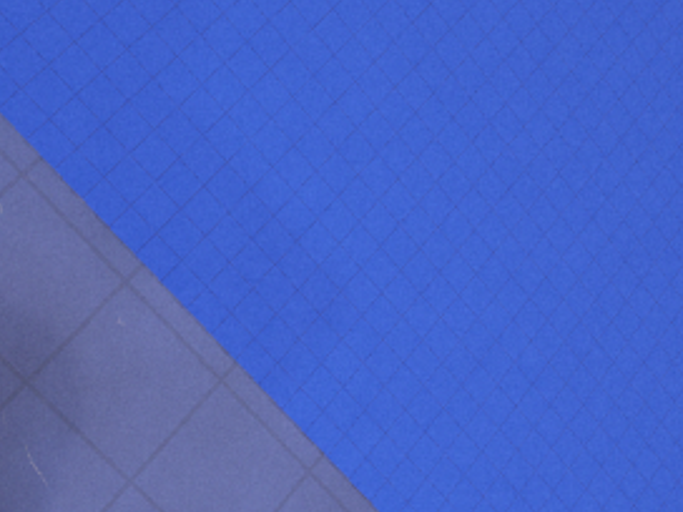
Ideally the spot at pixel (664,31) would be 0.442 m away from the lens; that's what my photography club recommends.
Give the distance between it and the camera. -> Approximately 1.556 m.
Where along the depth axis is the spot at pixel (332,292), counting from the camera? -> Approximately 1.1 m.
